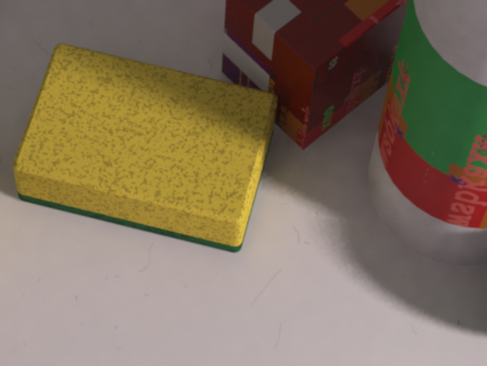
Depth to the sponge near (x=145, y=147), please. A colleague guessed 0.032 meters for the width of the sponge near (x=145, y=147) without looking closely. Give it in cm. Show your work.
Physical span ≈ 7.5 cm
Endpoints: (124, 225), (162, 67)
Span in the image = sqrt((162 - 124)^2 + (225 - 67)^2) = 163 px
Focal length ≈ 1600 px
Depth = focal length * physical span / span in the image = 1600 * 7.5 / 163 = 73.6 cm
